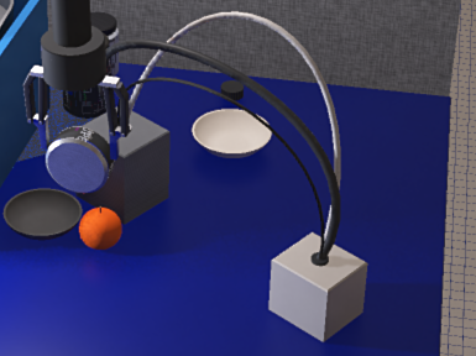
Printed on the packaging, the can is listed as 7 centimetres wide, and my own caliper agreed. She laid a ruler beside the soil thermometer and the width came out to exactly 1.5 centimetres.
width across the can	7 centimetres.
